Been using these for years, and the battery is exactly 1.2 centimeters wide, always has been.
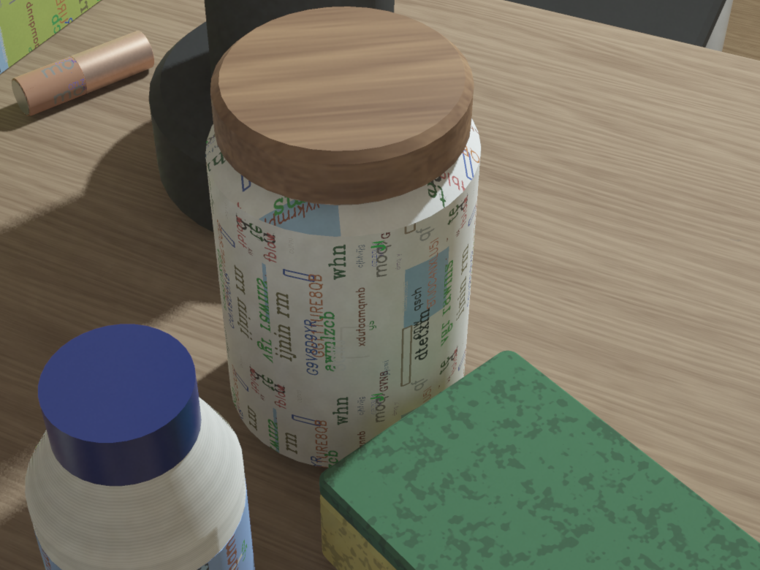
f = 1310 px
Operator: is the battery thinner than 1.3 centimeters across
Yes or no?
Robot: yes
